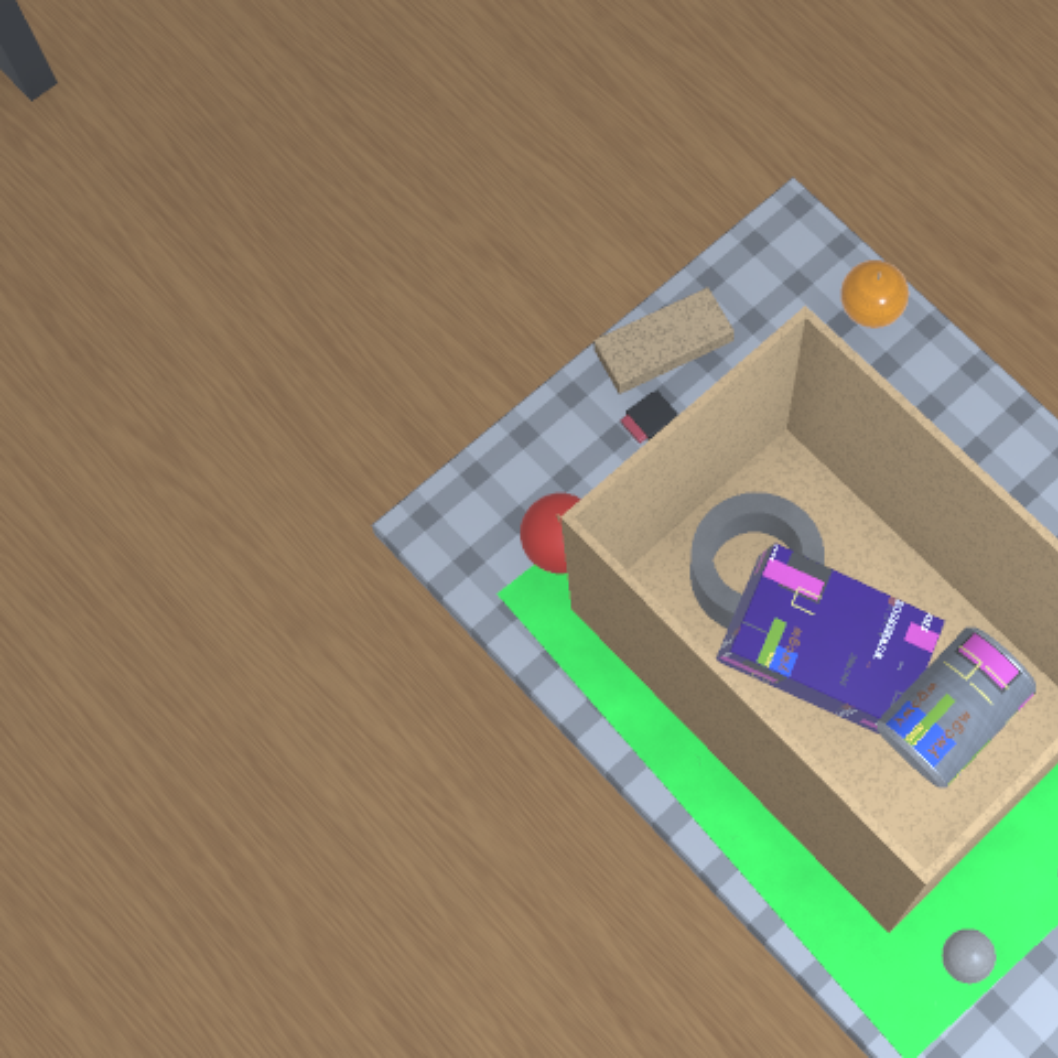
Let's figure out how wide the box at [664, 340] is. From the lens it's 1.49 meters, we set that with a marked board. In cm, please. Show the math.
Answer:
Depth ≈ 149.0 cm (as stated)
Endpoints: (651, 313), (676, 367)
Span in pixels = √((676 − 651)² + (367 − 313)²) = 60 px
Focal length ≈ 1900 px
Real span = depth × span in pixels / focal length = 149.0 × 60 / 1900 = 4.7 cm
